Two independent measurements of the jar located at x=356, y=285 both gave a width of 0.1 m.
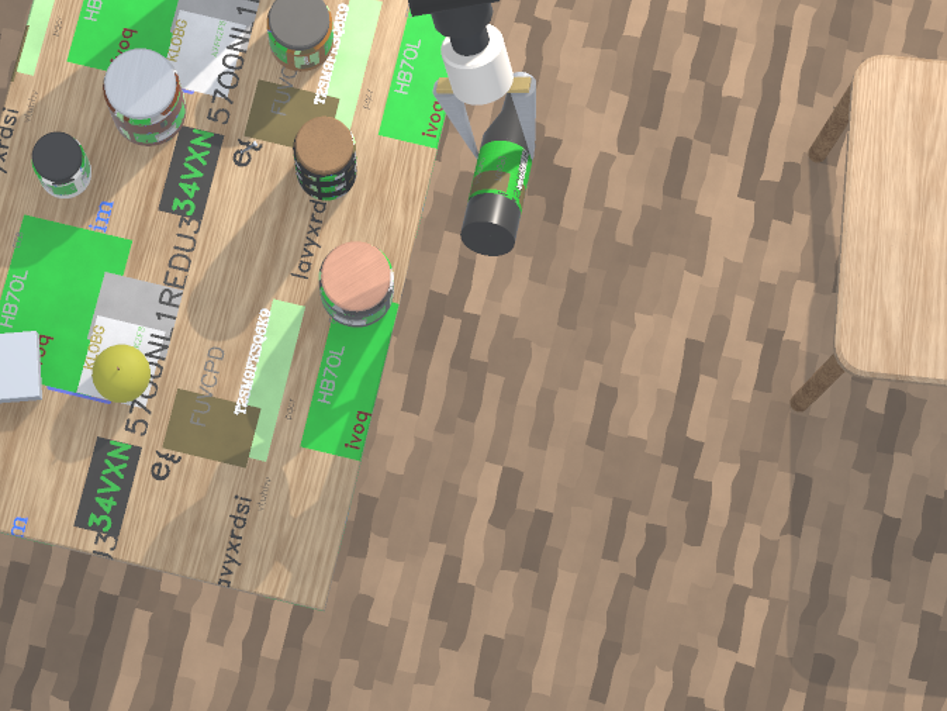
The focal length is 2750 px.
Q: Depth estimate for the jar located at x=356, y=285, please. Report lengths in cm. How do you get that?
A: Real size: about 10.0 cm (as stated)
Edge pixels: (320, 284), (393, 284)
Size in pixels = 393 - 320 = 73 px
Depth = focal length * real size / size in pixels = 2750 * 10.0 / 73 = 376.7 cm
